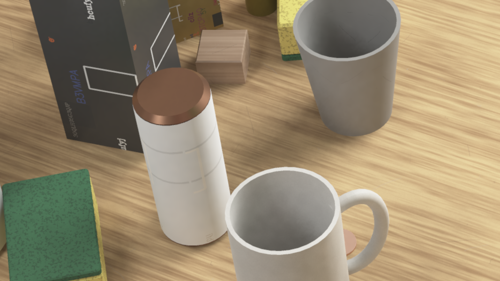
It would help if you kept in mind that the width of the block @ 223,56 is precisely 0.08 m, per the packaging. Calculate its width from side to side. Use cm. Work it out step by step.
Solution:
True size = 8.0 cm (as stated)
Answer: 8.0 cm
